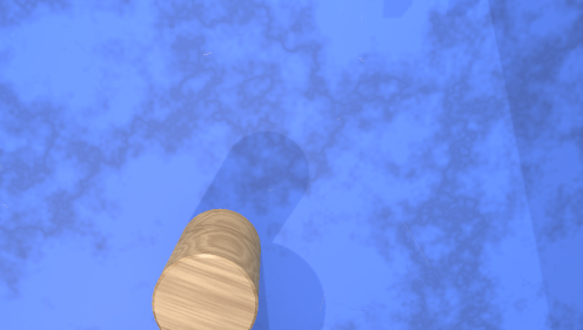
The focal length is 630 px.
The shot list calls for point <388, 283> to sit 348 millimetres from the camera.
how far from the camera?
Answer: 312 millimetres
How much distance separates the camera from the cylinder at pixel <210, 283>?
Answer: 229 millimetres
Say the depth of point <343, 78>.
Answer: 295 millimetres
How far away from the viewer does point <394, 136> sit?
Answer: 301 millimetres
